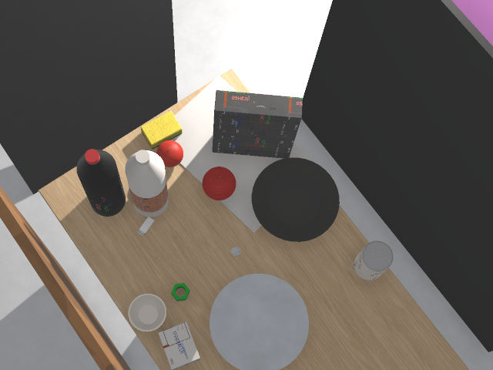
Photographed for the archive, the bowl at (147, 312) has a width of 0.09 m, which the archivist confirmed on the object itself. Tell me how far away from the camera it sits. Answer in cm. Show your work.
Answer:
Actual size = 9.0 cm (from the question)
Opposite edges: (129, 312), (166, 312)
Apparent size = 166 − 129 = 37 px
Focal length ≈ 770 px
Depth = focal length × actual size / apparent size = 770 × 9.0 / 37 = 187.3 cm
